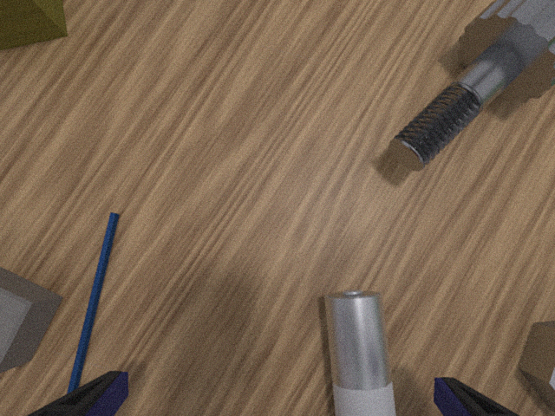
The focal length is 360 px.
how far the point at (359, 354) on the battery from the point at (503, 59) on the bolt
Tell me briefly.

Roughly 115 mm.

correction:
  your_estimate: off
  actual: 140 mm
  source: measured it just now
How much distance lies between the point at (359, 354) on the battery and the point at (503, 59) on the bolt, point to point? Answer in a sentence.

The answer is 140 mm.

